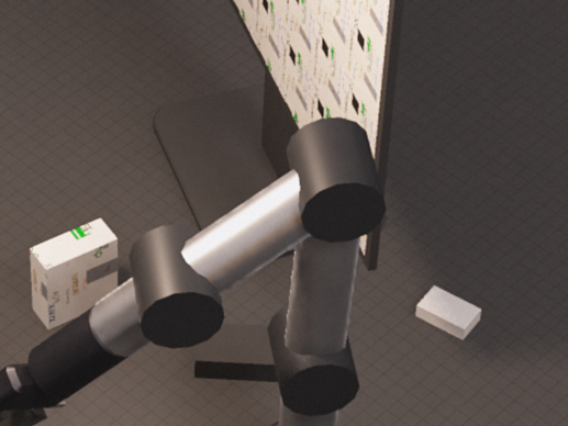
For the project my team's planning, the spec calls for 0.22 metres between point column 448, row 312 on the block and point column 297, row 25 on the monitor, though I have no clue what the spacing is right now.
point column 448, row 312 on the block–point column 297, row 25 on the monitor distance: 0.3 metres
